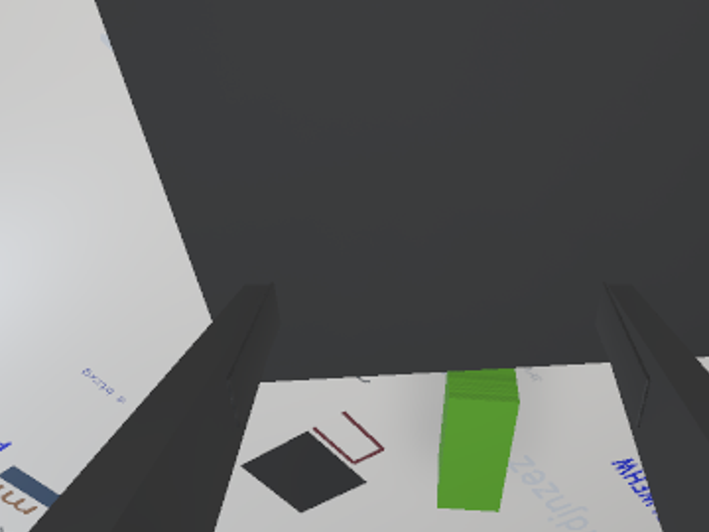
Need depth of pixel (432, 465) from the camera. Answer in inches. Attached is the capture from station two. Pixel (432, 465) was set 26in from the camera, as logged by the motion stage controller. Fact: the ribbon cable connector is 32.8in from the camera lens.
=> 26
